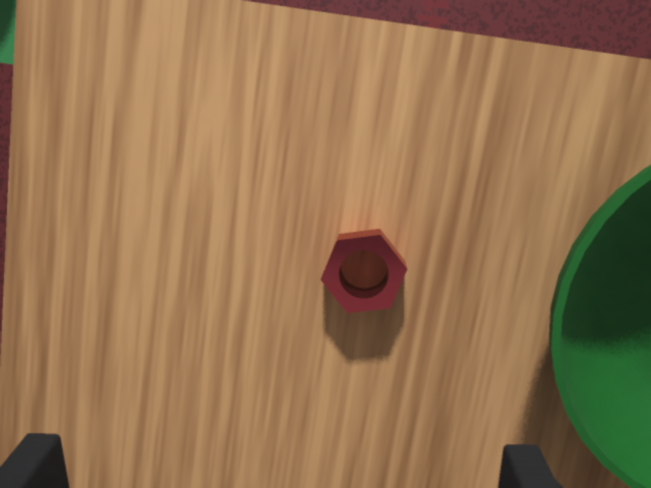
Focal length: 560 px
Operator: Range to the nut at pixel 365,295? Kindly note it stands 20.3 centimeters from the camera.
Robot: That's 20.3 centimeters.
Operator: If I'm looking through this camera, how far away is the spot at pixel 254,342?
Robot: The camera is 22 centimeters from the spot at pixel 254,342.
